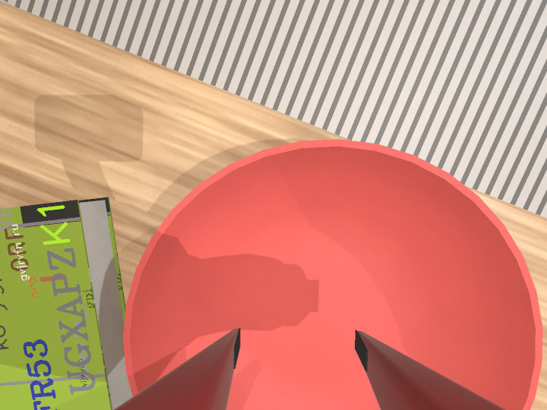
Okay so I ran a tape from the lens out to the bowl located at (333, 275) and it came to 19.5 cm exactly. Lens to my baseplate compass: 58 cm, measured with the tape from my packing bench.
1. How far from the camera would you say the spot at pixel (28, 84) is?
19.9 cm.
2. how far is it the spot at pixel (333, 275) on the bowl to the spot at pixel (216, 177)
9.6 cm
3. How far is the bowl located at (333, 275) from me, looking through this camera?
19.5 cm.
